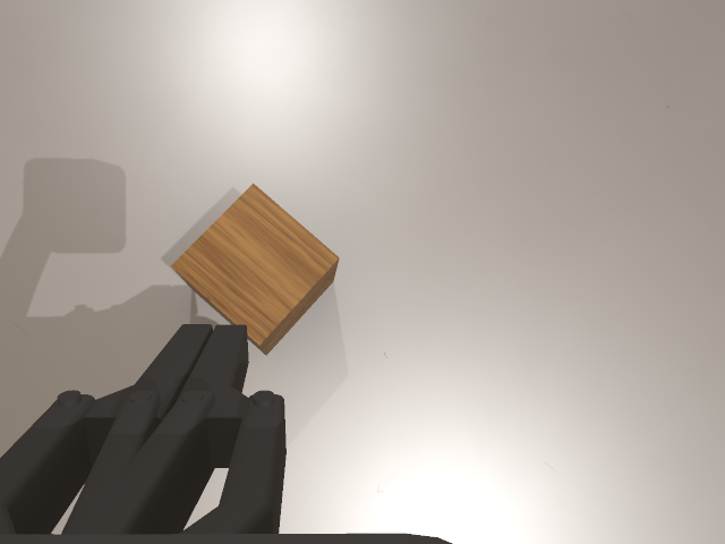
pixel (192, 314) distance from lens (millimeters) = 286
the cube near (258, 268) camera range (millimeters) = 246
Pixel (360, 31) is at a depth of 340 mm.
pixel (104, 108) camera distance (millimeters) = 315
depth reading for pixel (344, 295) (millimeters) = 306
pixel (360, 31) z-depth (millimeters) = 340
